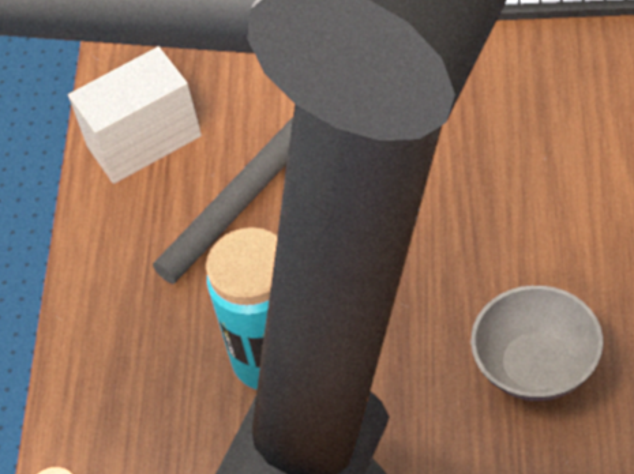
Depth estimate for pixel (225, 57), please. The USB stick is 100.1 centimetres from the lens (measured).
Around 151.5 centimetres.
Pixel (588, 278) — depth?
Around 133.3 centimetres.
